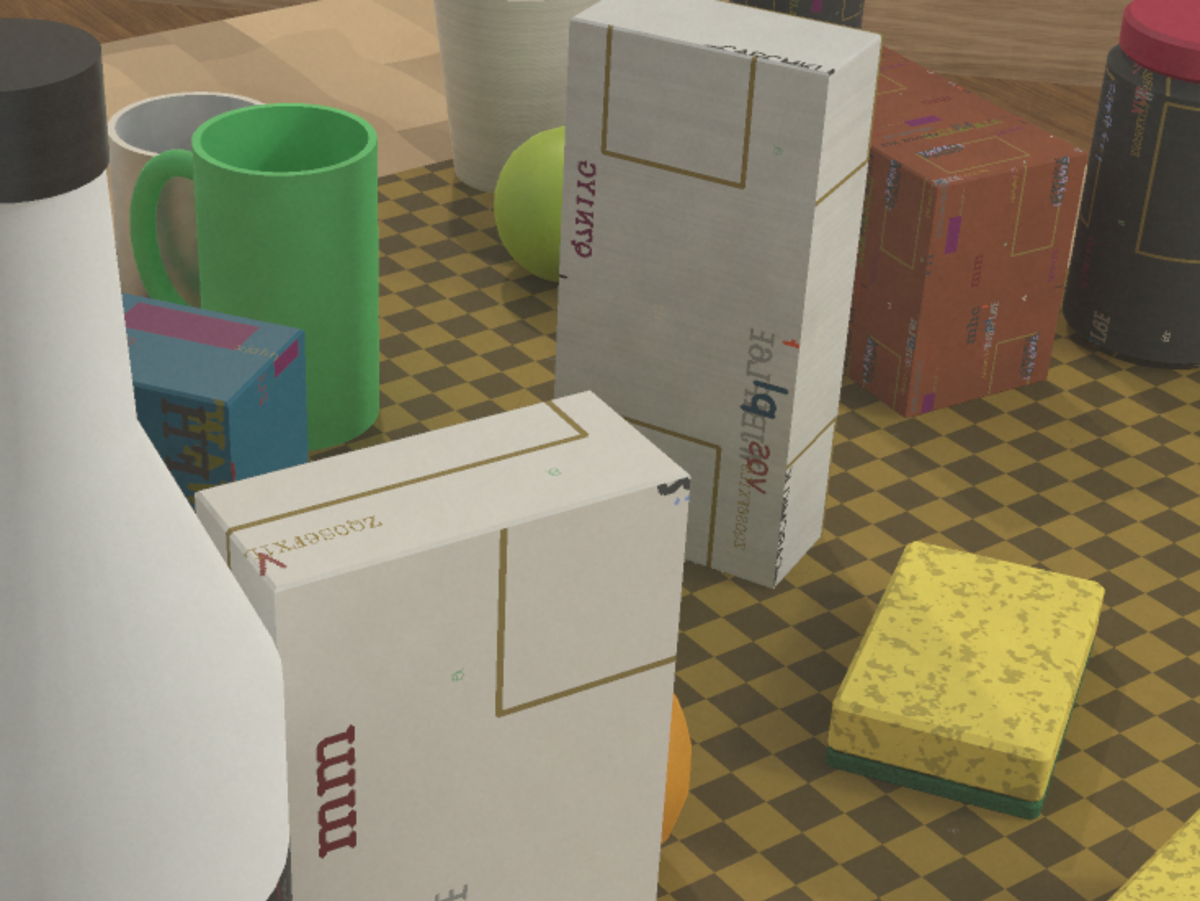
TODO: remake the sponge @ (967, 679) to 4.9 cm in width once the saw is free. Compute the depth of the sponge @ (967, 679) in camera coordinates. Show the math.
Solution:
Real size: about 6.4 cm
Opposite edges: (858, 646), (1073, 704)
Size in the image = sqrt((1073 - 858)^2 + (704 - 646)^2) = 223 px
Focal length: about 2180 px
Distance = focal length * real size / size in the image = 2180 * 6.4 / 223 = 62.6 cm
